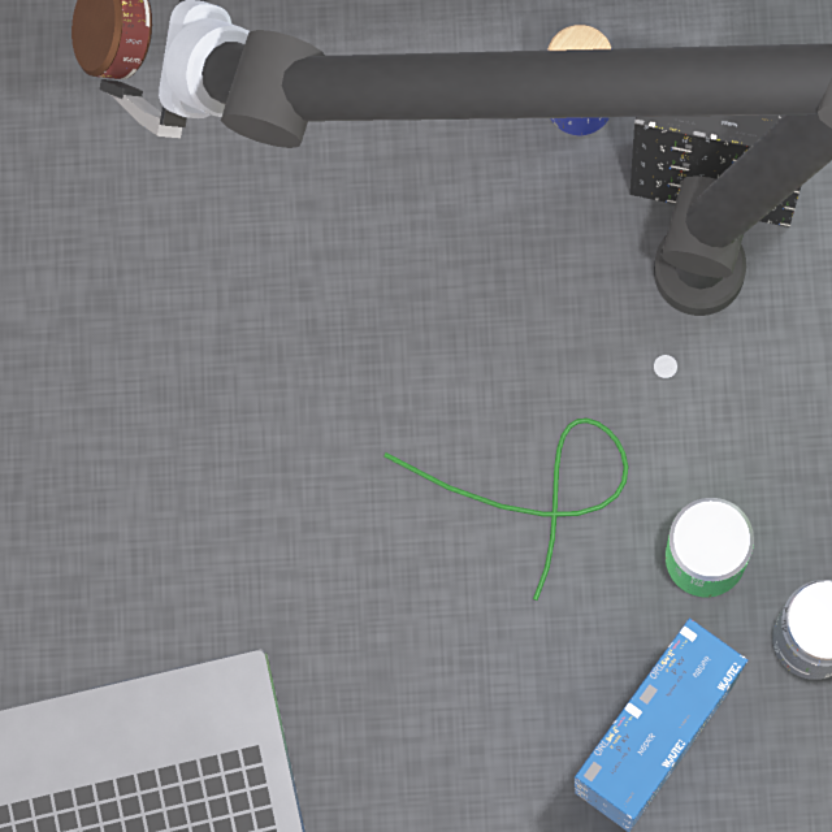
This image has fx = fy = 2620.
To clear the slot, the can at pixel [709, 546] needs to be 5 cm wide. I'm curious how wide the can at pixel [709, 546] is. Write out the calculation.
Distance ≈ 228.0 cm
Edge pixels: (668, 537), (749, 557)
Apparent size = √((749 - 668)² + (557 - 537)²) = 83 px
True size = distance · apparent size / focal length = 228.0 · 83 / 2620 = 7.2 cm
